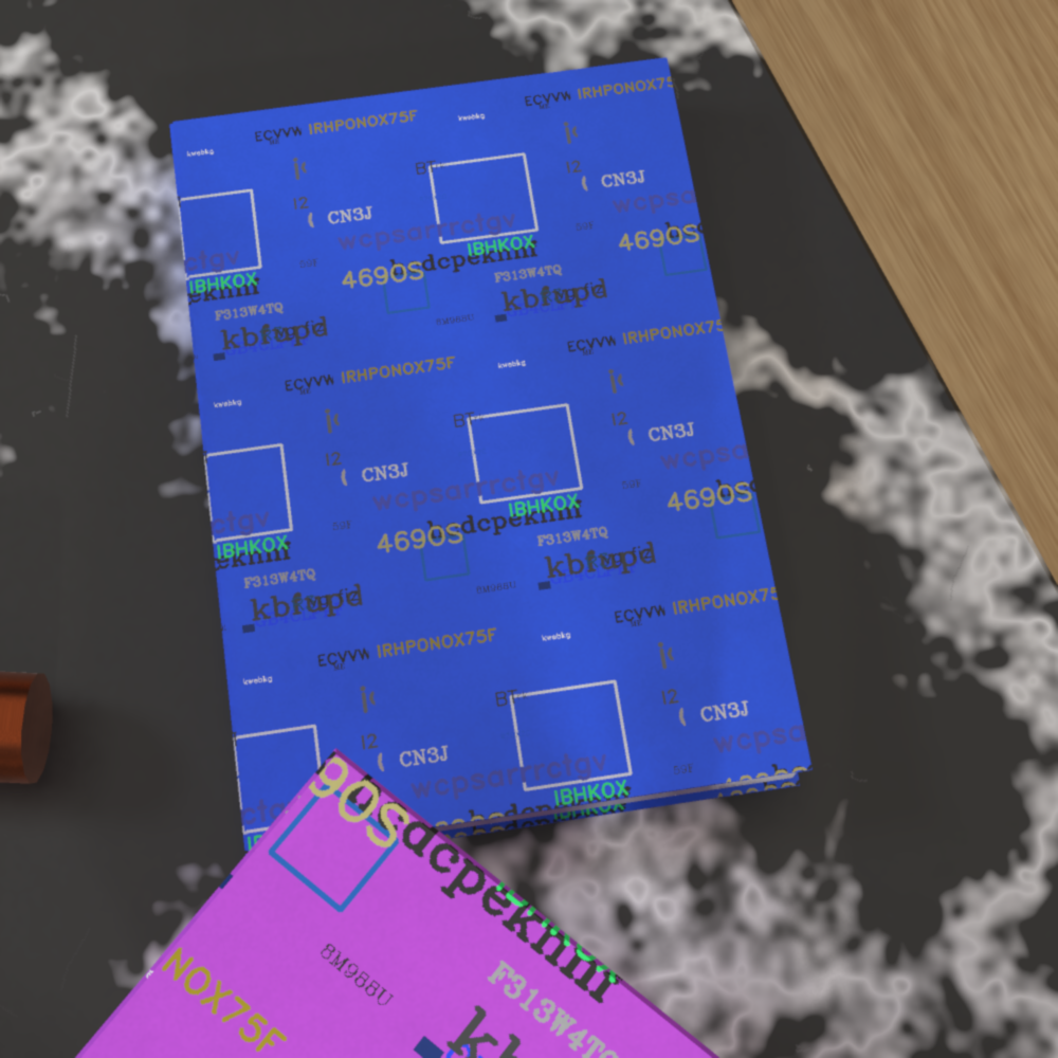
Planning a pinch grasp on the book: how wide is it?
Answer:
~13.4 cm.
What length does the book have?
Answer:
~19.7 cm.
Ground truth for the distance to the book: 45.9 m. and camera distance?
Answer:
45.9 m can't be right. It looks like about 45.9 cm.
